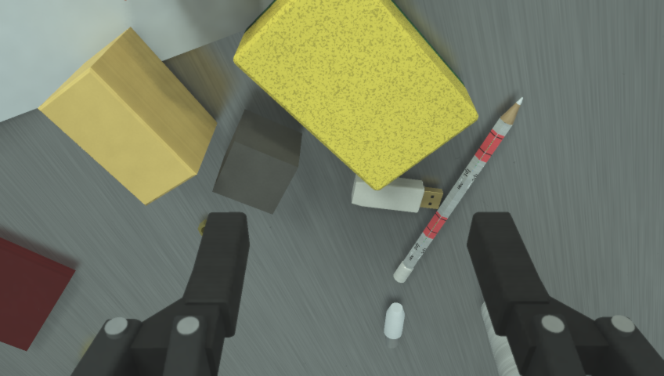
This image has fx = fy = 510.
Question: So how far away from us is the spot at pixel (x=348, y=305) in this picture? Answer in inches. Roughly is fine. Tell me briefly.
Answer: 14 inches, roughly.

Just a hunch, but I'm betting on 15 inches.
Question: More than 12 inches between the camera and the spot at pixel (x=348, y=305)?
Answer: yes

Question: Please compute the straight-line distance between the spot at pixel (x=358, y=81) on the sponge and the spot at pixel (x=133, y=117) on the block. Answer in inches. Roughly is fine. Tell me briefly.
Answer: approx 4 inches

